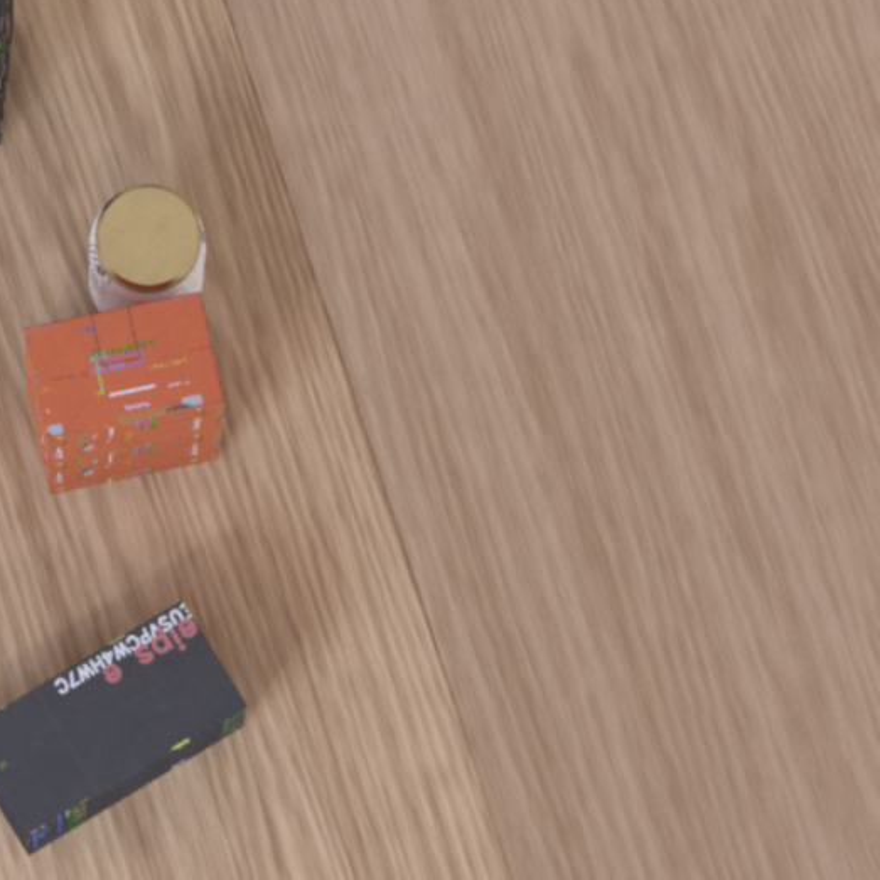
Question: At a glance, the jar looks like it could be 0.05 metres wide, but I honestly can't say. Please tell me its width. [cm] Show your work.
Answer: Depth ≈ 364.4 cm
Endpoints: (90, 255), (202, 231)
Span in pixels = sqrt((202 - 90)^2 + (255 - 231)^2) = 115 px
Focal length ≈ 6990 px
Real span = depth * span in pixels / focal length = 364.4 * 115 / 6990 = 6.0 cm
